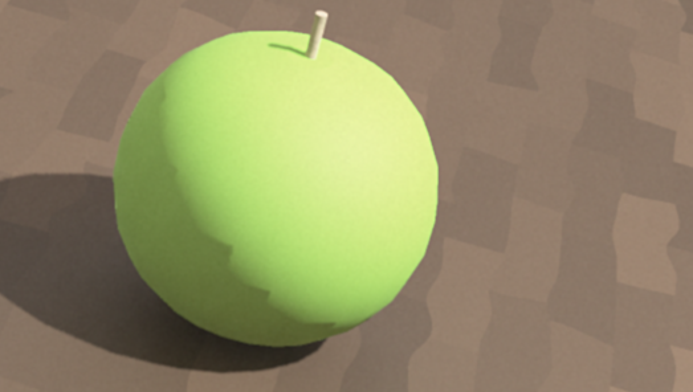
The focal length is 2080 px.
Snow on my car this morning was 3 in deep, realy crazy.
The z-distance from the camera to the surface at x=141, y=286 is 18 in.
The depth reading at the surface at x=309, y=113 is 17 in.
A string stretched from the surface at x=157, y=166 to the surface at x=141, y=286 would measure 2 in.
